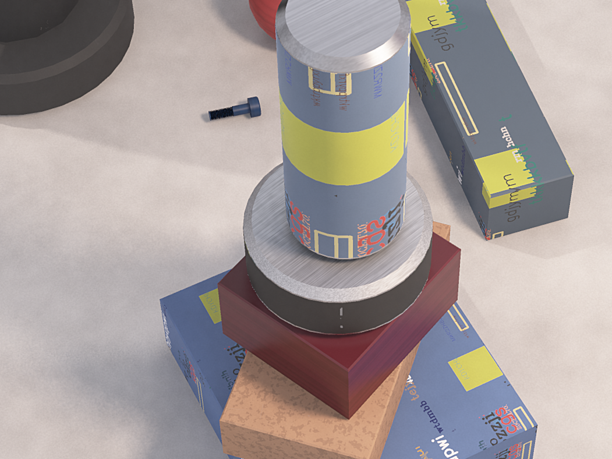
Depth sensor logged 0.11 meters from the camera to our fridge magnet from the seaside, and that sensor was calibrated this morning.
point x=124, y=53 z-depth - 1.11 meters
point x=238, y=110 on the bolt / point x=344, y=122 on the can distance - 0.33 meters
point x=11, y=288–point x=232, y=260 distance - 0.12 meters
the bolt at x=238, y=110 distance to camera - 1.08 meters
